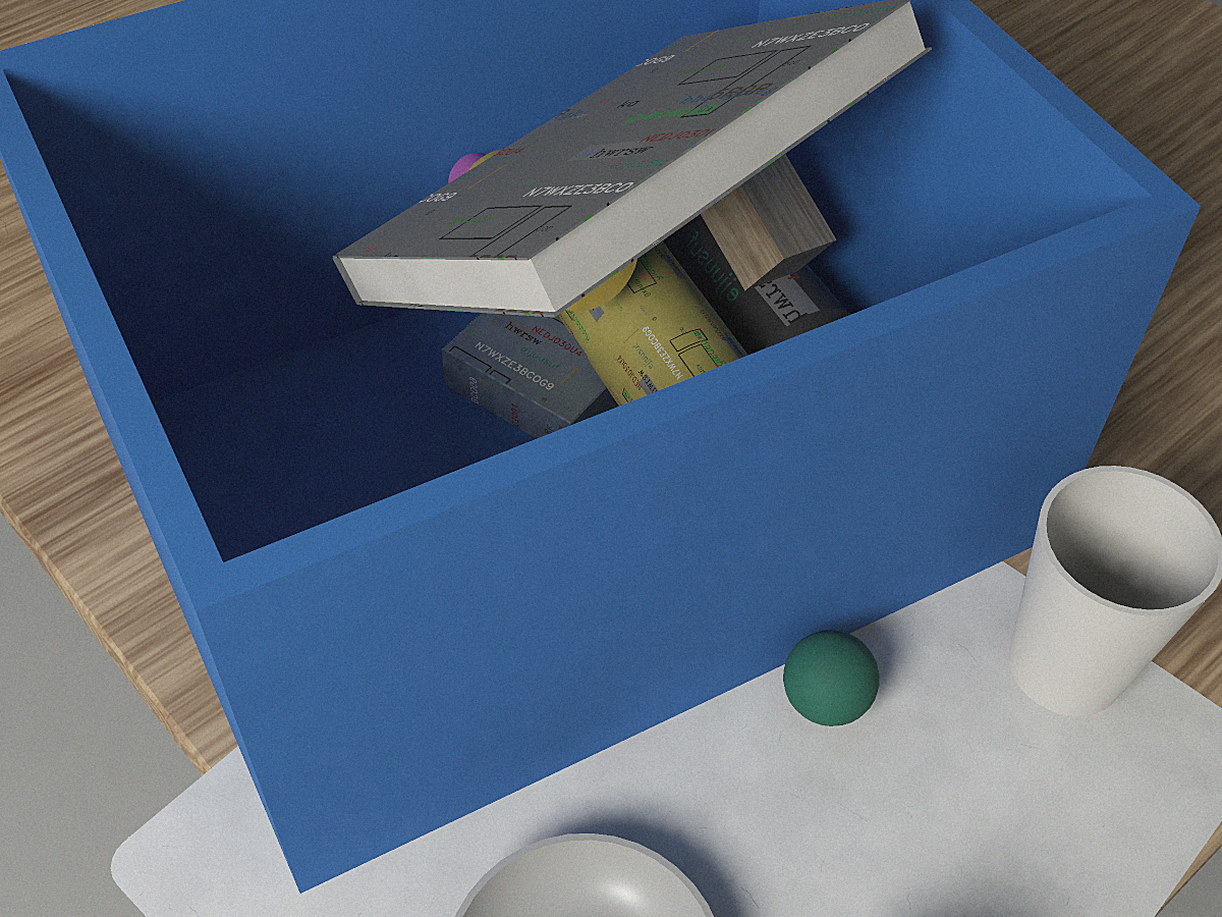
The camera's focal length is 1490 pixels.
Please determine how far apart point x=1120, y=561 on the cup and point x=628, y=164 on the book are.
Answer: Approximately 11.6in
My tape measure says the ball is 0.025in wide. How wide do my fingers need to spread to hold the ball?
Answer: It looks closer to 1.6in, so I'd double-check that 0.025in.
